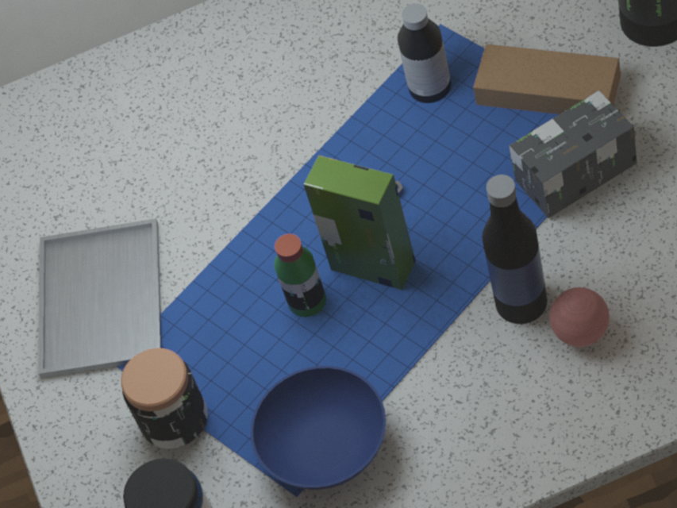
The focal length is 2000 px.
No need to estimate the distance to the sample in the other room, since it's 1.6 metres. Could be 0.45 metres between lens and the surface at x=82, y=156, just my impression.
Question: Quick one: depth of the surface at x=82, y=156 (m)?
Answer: Estimated at 2.52 metres.

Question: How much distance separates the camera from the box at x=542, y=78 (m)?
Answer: Approximately 2.41 metres.

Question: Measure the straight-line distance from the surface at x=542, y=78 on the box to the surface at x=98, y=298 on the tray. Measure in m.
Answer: 0.59 metres or so.

